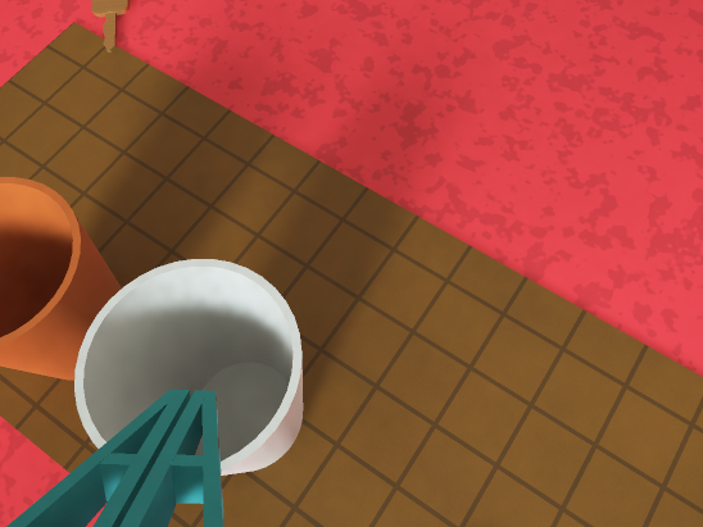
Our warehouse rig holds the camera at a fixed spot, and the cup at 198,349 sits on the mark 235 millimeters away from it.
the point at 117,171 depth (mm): 306
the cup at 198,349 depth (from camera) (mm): 235
